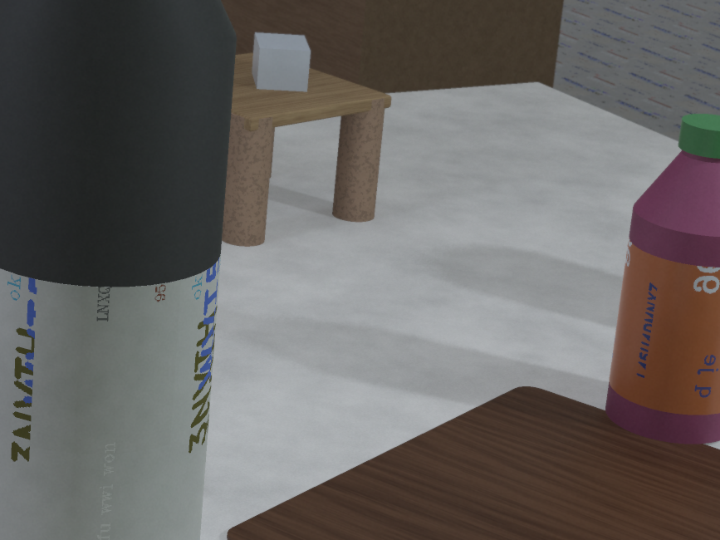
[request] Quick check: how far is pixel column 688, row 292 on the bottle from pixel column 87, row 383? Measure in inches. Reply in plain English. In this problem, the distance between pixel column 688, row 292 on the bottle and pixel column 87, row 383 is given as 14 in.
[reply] I get 14 in.
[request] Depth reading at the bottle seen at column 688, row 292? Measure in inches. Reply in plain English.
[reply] That's 38.1 in.
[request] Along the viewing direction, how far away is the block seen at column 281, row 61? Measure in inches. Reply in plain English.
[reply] 48.6 in.
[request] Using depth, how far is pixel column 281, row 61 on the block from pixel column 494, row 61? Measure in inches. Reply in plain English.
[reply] I get 108.3 in.
